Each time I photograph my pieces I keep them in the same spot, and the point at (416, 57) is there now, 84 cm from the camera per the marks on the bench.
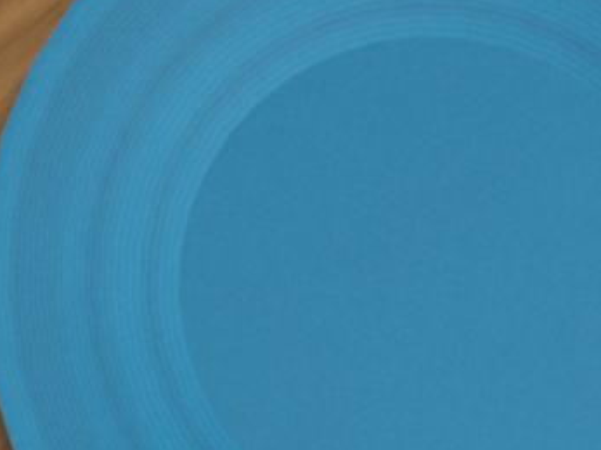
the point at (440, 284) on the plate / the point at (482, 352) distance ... 2.4 cm
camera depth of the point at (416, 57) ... 84 cm
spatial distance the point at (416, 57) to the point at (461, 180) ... 4.2 cm
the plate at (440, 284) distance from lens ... 82.4 cm
